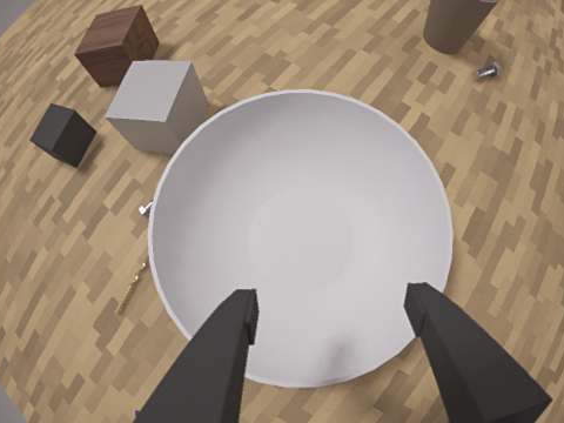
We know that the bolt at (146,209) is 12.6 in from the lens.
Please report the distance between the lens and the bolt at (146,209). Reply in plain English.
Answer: It's 12.6 in away.
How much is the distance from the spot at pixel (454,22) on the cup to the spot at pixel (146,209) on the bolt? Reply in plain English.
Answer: Straight line: 16.8 in.
